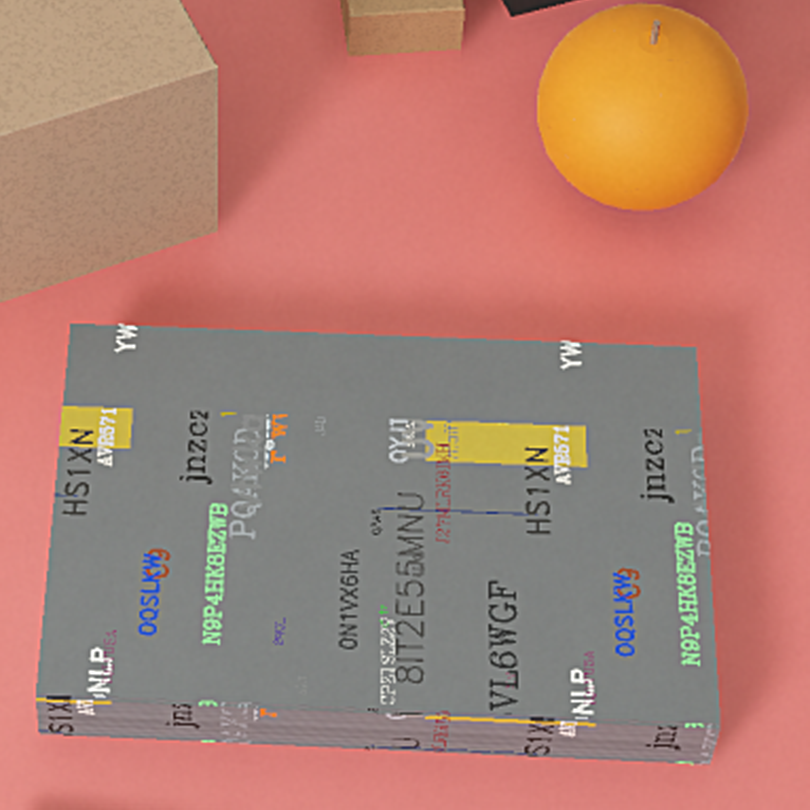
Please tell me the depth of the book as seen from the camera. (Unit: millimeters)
970 millimeters.
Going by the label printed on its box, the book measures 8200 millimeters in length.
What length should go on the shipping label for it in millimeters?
It looks closer to 215 millimeters, so I'd double-check that 8200 millimeters.
